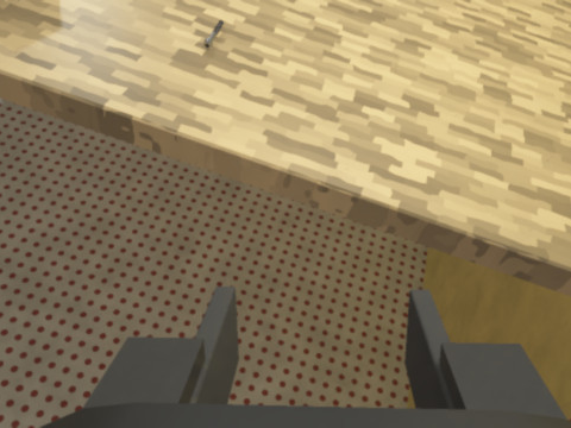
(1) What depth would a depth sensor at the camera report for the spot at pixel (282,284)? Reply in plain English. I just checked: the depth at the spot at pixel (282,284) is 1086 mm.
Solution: The answer is 1086 mm.
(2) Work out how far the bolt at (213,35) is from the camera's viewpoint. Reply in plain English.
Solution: 465 mm from the camera.
